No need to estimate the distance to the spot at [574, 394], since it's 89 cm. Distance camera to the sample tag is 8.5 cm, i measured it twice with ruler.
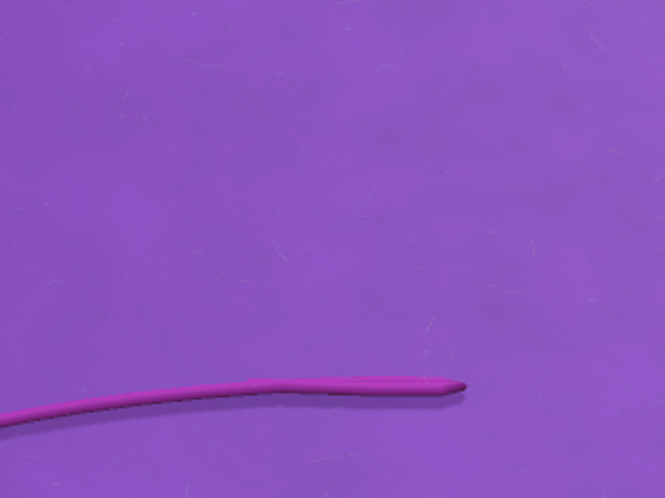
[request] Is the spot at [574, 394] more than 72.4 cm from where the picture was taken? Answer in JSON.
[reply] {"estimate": true}
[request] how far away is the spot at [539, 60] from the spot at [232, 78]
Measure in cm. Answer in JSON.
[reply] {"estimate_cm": 10.5}
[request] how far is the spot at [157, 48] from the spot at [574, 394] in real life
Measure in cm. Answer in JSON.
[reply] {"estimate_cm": 20.8}
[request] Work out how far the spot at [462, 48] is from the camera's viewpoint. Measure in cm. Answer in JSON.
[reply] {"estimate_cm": 100}
